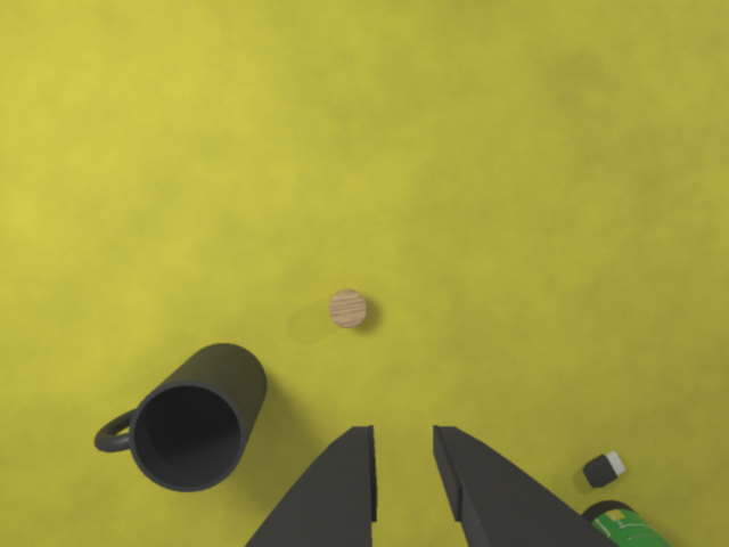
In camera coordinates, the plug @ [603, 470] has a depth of 41.6 centimeters.
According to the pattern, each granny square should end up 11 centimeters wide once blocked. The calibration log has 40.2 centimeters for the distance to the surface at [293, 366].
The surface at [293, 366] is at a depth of 40.2 centimeters.
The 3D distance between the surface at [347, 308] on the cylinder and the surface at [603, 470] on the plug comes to 24.1 centimeters.
